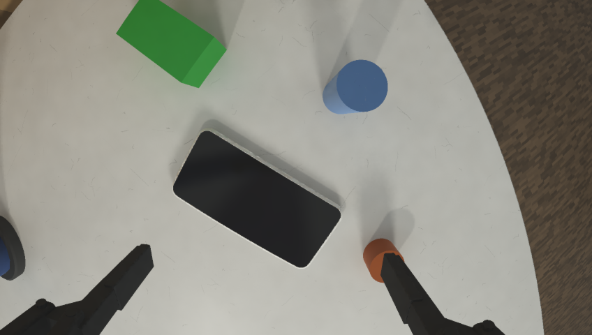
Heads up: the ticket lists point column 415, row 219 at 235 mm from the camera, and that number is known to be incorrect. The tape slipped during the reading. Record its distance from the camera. The camera is 267 mm from point column 415, row 219.
